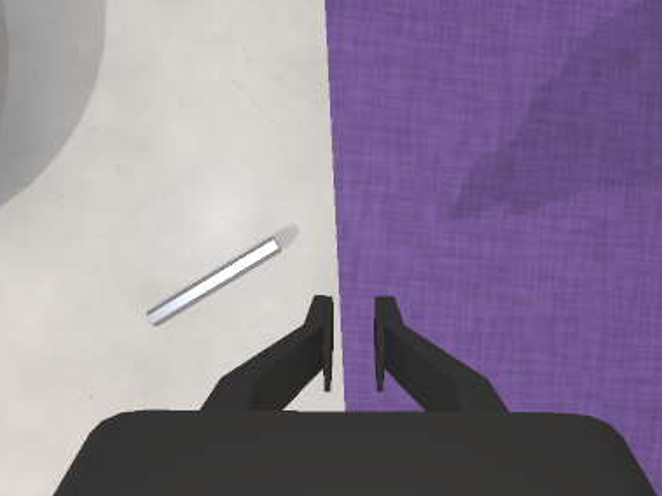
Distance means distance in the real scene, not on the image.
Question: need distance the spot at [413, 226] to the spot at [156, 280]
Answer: 10.8 cm.

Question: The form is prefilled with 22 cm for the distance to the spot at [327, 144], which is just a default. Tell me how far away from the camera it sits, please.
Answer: 21.6 cm.

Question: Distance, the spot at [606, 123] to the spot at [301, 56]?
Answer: 13.2 cm.

